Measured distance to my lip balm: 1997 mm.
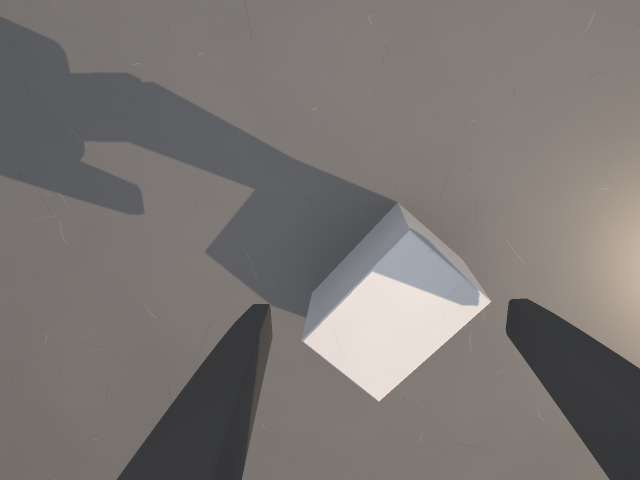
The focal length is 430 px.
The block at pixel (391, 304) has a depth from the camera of 158 mm.
